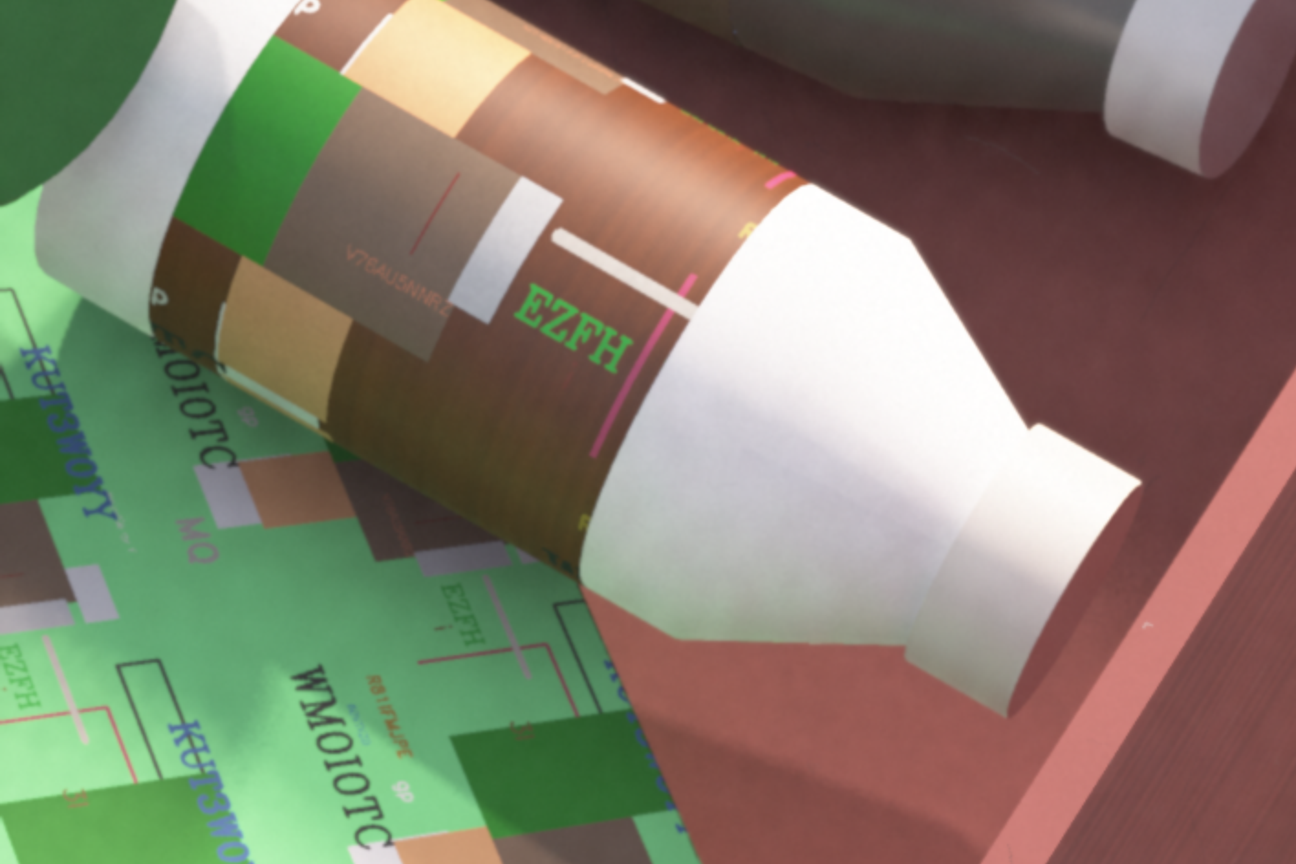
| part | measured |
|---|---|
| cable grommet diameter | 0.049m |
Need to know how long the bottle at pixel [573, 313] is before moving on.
0.118m

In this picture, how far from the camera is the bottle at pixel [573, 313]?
0.643m

